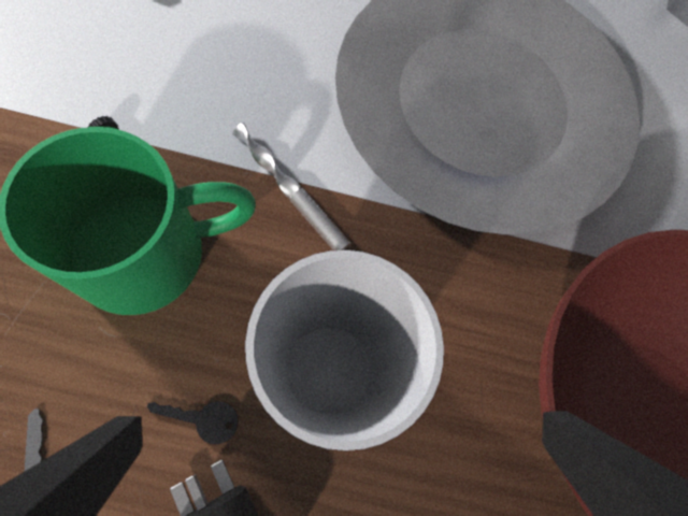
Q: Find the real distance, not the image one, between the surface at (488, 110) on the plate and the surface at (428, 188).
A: The straight-line distance between the surface at (488, 110) on the plate and the surface at (428, 188) is 86 millimetres.
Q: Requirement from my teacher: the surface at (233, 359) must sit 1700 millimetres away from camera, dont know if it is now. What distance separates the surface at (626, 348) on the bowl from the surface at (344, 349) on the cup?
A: Straight-line distance, the surface at (626, 348) on the bowl to the surface at (344, 349) on the cup: 176 millimetres.
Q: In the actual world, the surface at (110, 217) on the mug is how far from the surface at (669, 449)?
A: Going straight from the surface at (110, 217) on the mug to the surface at (669, 449) covers 360 millimetres.
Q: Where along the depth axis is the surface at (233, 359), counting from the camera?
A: Relative to the camera, the surface at (233, 359) sits at a depth of 287 millimetres.
